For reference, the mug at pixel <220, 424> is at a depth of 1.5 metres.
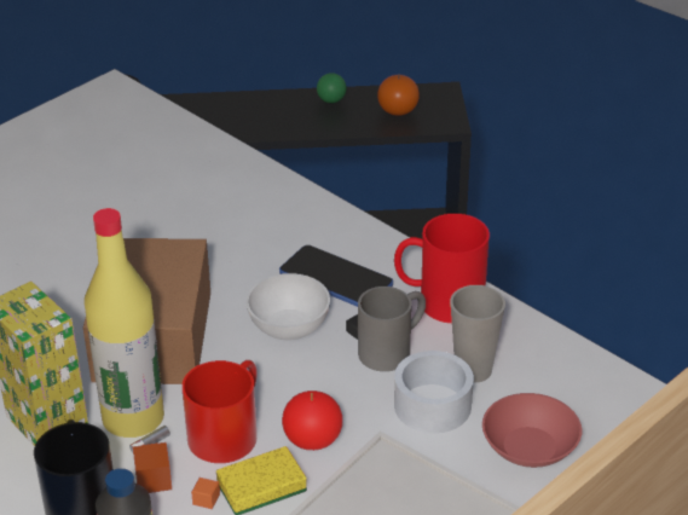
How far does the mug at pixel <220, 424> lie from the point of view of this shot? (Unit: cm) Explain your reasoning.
Depth ≈ 150.0 cm (your figure)
So the depth is 150.0 cm.
